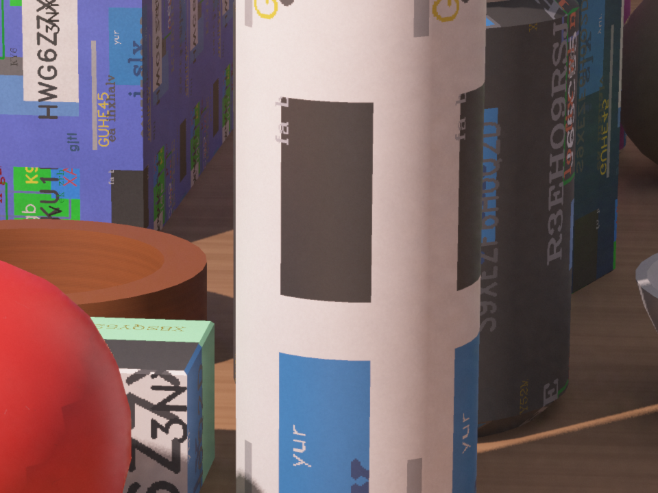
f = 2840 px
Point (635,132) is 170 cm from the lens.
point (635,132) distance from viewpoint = 170 cm
